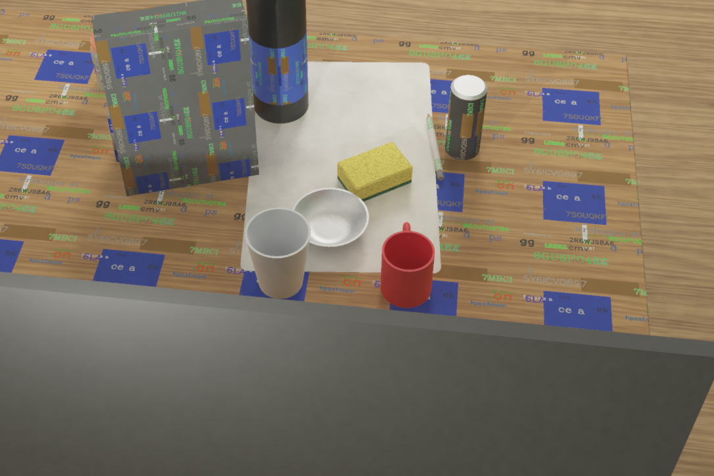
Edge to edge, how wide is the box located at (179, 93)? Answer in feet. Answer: 0.7 ft
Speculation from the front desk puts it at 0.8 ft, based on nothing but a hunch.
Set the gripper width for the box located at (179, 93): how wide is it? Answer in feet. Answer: 0.7 ft
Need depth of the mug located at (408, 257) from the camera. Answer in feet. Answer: 5.1 ft
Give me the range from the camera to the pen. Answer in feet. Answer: 5.6 ft
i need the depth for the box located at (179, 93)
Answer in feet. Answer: 5.1 ft
